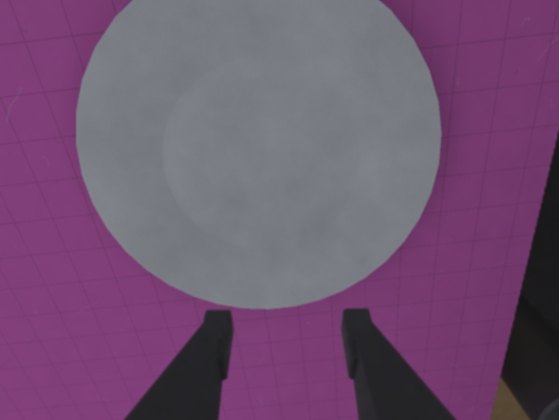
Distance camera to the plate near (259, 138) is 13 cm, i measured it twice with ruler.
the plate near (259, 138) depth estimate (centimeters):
13
